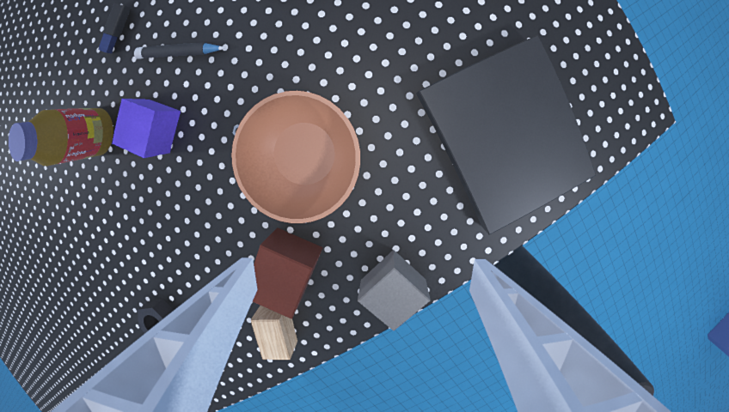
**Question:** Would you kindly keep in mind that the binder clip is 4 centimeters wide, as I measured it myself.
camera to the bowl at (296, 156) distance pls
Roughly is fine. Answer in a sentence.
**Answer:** The range from the camera to the bowl at (296, 156) is 26 centimeters.

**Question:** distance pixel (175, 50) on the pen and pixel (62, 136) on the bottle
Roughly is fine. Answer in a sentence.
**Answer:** As the crow flies, pixel (175, 50) on the pen to pixel (62, 136) on the bottle is 12 centimeters.

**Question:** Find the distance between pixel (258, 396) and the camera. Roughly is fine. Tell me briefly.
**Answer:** The distance from the camera to pixel (258, 396) is 111 centimeters.

